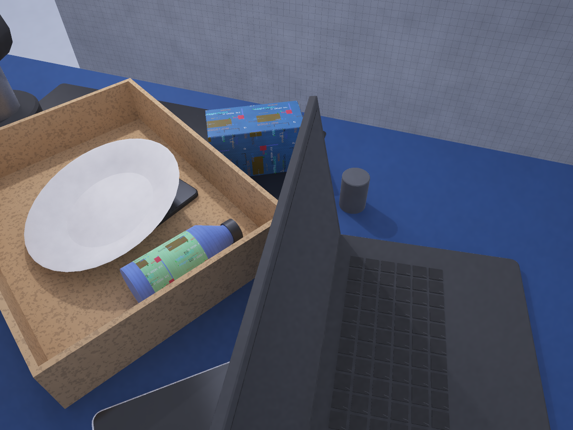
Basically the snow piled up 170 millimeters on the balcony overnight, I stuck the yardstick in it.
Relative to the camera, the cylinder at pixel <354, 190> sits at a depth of 588 millimeters.
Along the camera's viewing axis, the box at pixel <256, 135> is 622 millimeters out.
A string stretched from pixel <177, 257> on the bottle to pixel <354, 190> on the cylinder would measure 242 millimeters.
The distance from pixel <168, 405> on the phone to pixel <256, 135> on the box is 358 millimeters.
